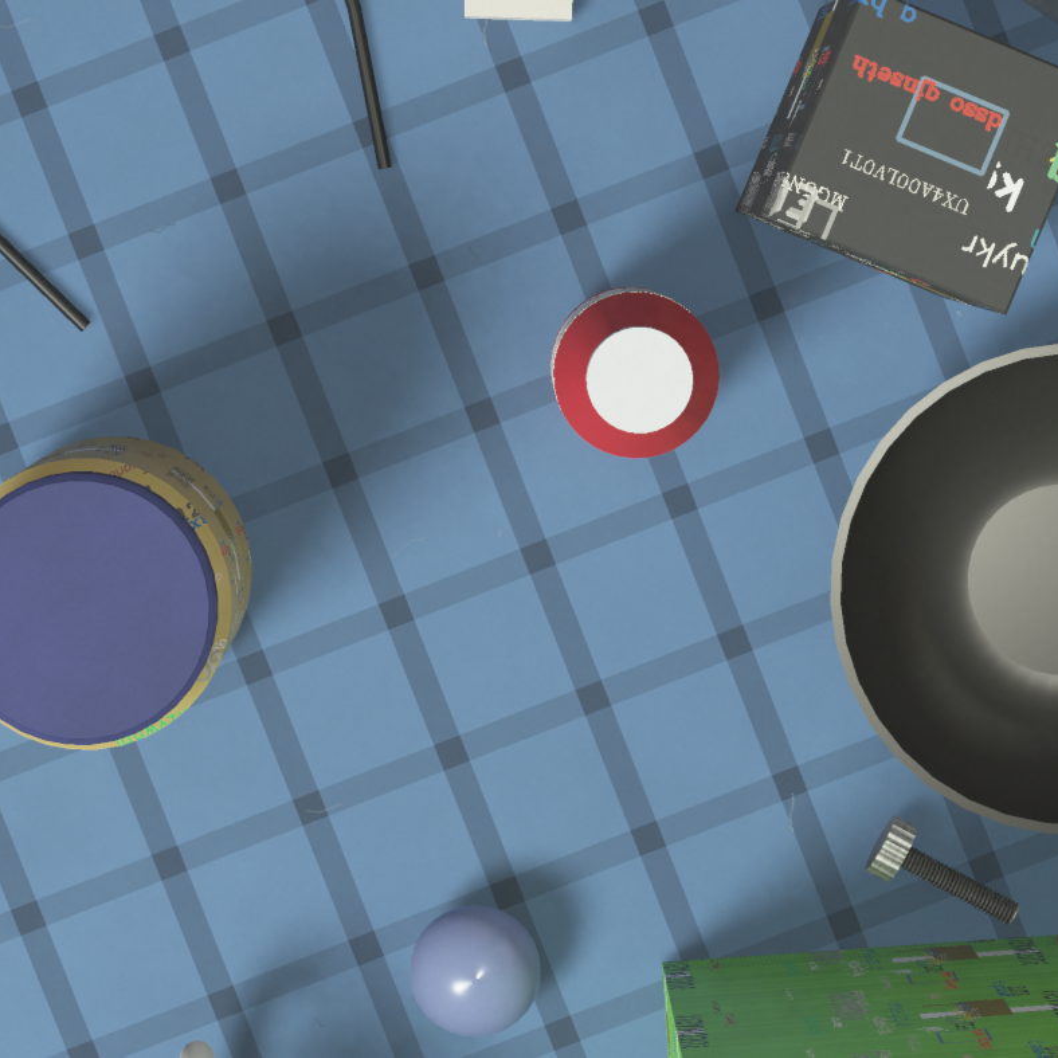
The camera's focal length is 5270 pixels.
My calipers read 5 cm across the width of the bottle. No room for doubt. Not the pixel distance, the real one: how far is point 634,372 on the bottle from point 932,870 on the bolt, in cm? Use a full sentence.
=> The vector from point 634,372 on the bottle to point 932,870 on the bolt has a length of 21 cm.
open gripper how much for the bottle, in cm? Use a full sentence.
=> Measured across, the bottle comes to 5 cm.
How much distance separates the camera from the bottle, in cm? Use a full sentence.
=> The bottle is at a depth of 150 cm.
